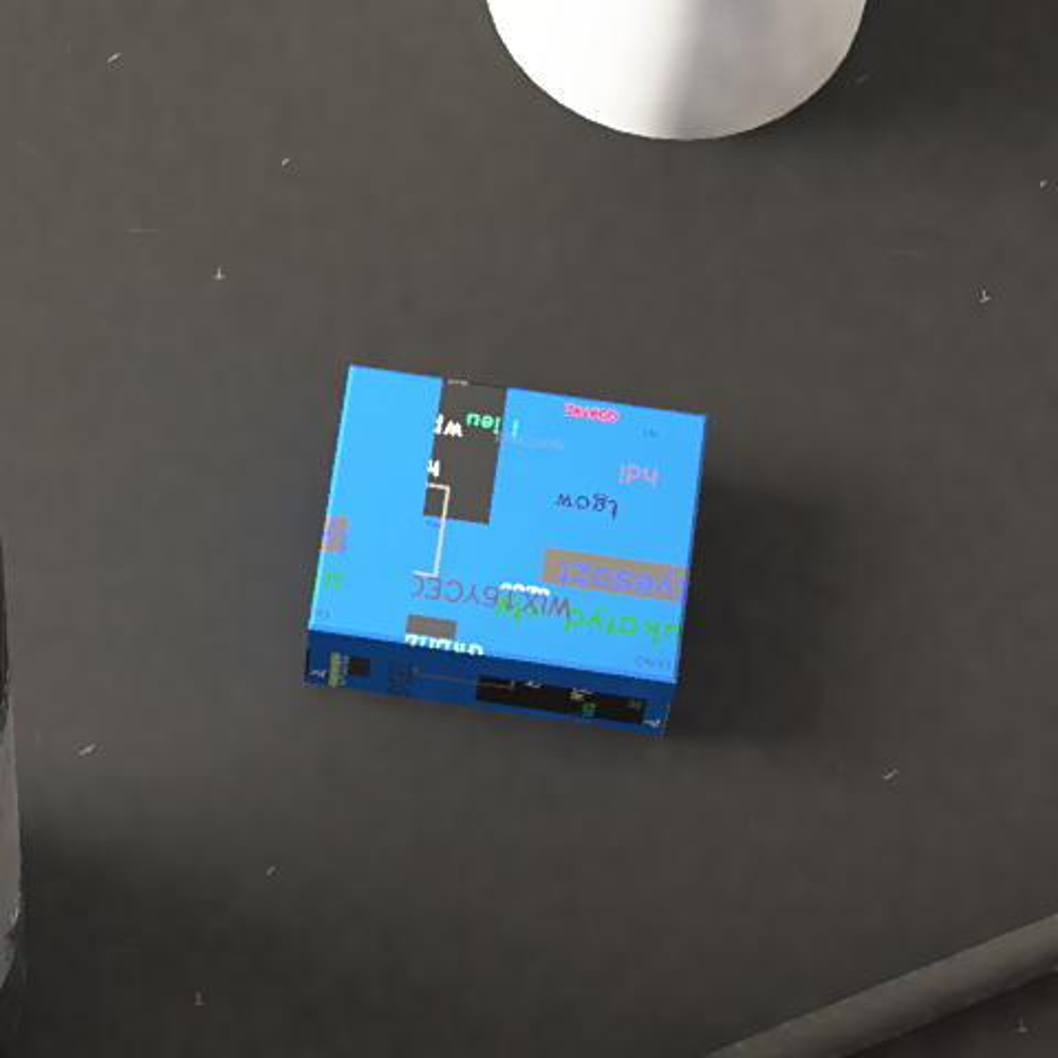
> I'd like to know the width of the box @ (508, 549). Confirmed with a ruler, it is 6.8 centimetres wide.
6.8 centimetres wide.
